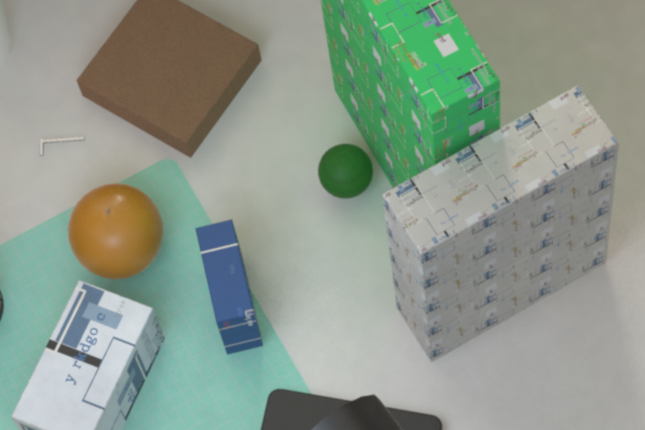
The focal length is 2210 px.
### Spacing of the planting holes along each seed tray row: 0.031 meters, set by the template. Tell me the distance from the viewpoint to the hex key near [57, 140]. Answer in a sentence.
Along the camera's viewing axis, the hex key near [57, 140] is 1.9 meters out.

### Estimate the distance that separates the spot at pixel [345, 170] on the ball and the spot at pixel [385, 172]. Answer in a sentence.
The spot at pixel [345, 170] on the ball and the spot at pixel [385, 172] are 0.05 meters apart.

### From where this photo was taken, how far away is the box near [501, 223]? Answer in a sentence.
The box near [501, 223] sits 1.62 meters from the camera.

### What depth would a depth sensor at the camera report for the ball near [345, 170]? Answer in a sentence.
In camera coordinates, the ball near [345, 170] has a depth of 1.82 meters.

